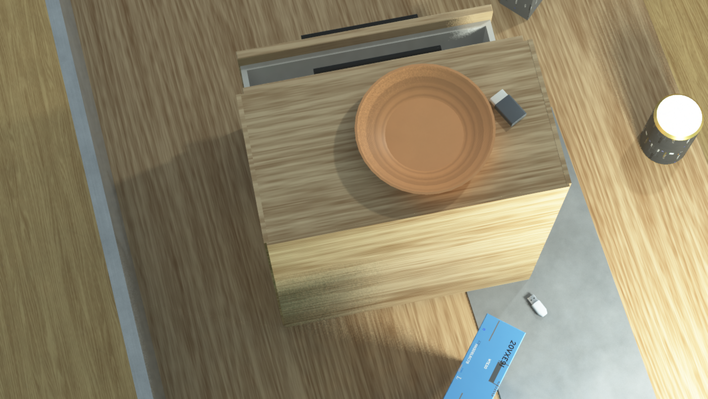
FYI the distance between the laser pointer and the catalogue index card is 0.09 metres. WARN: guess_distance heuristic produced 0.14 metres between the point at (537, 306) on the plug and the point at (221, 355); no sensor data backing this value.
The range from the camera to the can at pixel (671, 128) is 1.96 metres.
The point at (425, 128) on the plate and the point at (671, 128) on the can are 0.5 metres apart.
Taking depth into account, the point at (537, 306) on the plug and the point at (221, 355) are 0.47 metres apart.
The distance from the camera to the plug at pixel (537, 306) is 1.97 metres.
